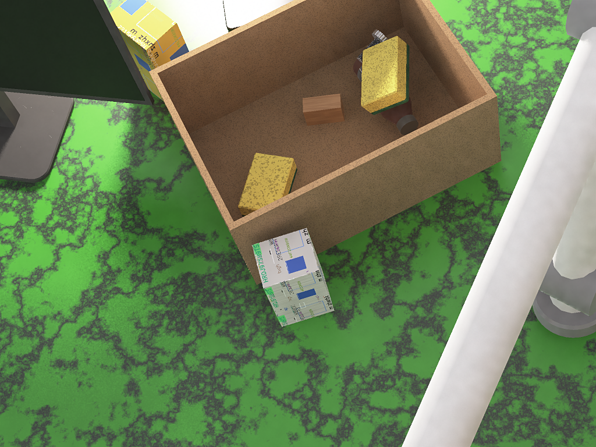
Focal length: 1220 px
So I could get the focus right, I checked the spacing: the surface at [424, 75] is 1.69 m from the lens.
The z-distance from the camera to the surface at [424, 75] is 1.69 m.
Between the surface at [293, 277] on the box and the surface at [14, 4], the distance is 0.46 m.
